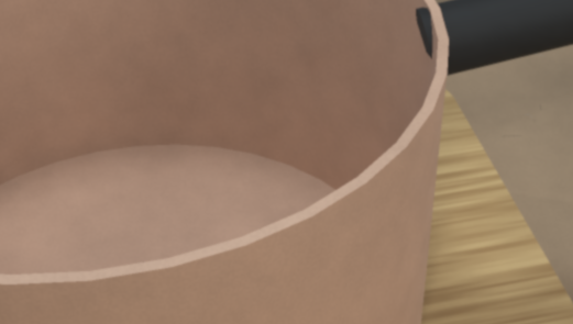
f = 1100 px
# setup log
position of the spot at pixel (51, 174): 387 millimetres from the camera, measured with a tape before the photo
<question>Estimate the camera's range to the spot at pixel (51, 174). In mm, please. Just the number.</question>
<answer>387</answer>
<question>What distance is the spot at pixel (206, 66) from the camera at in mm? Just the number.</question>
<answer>376</answer>
